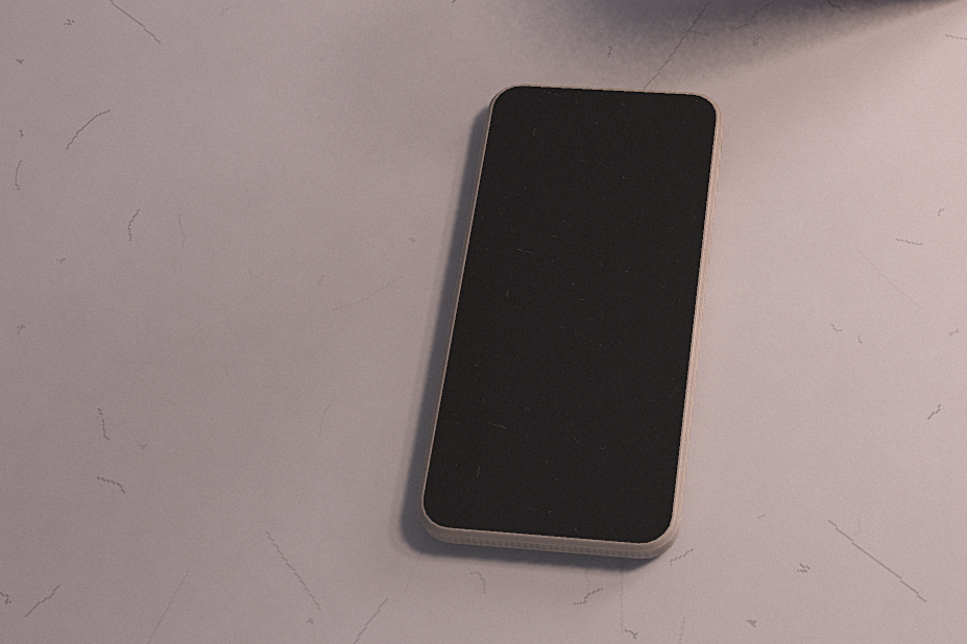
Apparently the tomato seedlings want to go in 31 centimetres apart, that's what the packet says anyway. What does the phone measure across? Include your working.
Distance from the camera ≈ 46.9 cm
Edges: (453, 305), (701, 331)
Apparent span = √((701 − 453)² + (331 − 305)²) = 249 px
Focal length ≈ 1660 px
Actual span = distance from the camera × apparent span / focal length = 46.9 × 249 / 1660 = 7.0 cm
